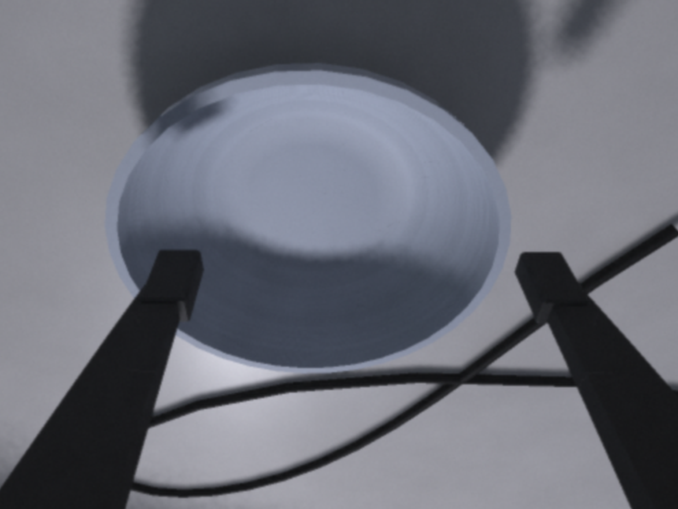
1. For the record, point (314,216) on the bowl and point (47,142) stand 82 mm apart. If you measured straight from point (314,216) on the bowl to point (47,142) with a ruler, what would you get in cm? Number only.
8.2
